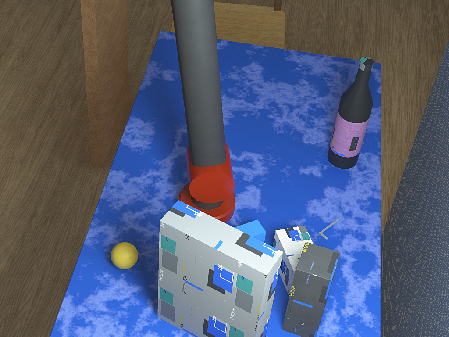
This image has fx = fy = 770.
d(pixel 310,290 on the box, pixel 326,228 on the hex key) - 0.33 m.
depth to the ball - 1.58 m.
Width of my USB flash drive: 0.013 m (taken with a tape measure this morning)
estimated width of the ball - 0.06 m.
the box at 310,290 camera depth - 1.43 m.
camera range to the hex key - 1.74 m.
